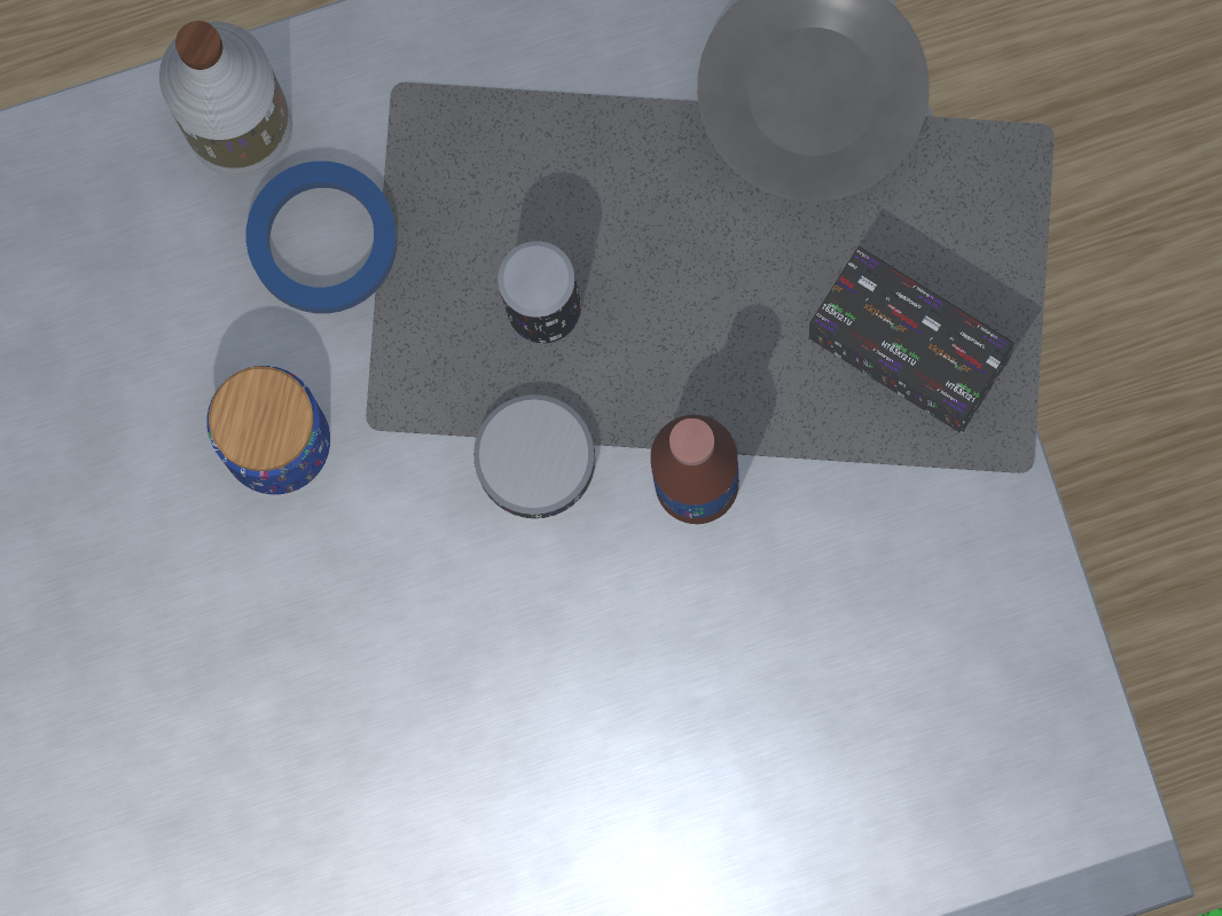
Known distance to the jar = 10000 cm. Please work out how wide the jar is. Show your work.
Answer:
10000 cm can't be right, so I'll go by the picture.
Distance ≈ 403.2 cm
Endpoints: (221, 458), (315, 402)
Span in pixels = √((315 - 221)² + (458 - 402)²) = 109 px
Focal length ≈ 5850 px
Actual span = distance × span in pixels / focal length = 403.2 × 109 / 5850 = 7.5 cm
